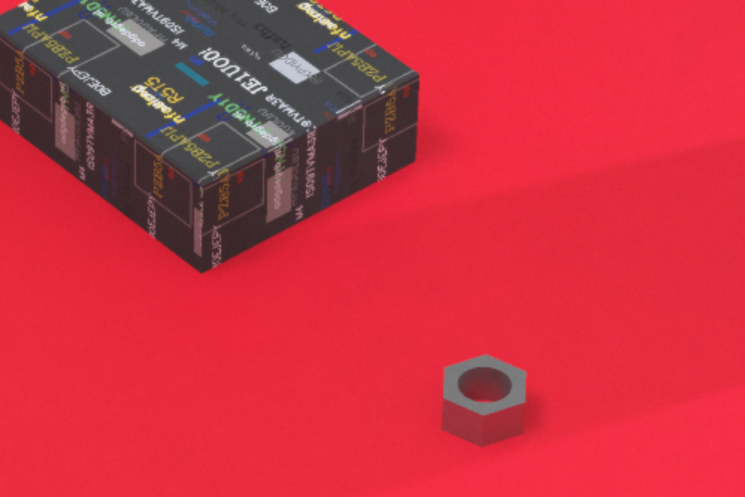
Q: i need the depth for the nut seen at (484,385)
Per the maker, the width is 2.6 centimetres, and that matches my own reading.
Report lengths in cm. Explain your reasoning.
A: Physical span = 2.6 cm, as given
Edge pixels: (444, 400), (524, 400)
Apparent span = 524 − 444 = 80 px
Focal length ≈ 4920 px
Depth = focal length × physical span ÷ apparent span = 4920 × 2.6 ÷ 80 = 159.9 cm
